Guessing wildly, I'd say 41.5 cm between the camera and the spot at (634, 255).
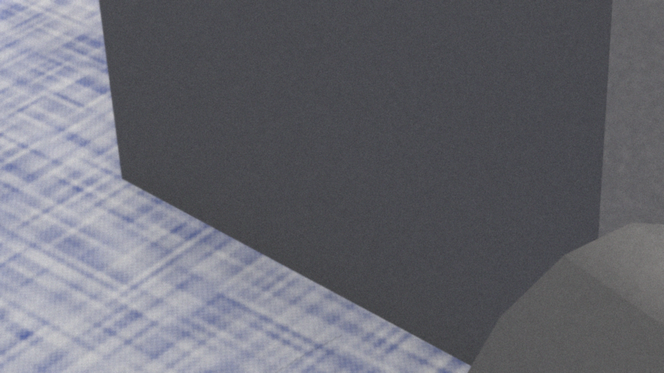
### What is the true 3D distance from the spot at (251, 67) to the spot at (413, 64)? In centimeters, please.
9.1

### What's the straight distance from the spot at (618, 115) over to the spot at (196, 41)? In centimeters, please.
20.3

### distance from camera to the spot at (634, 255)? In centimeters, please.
37.4

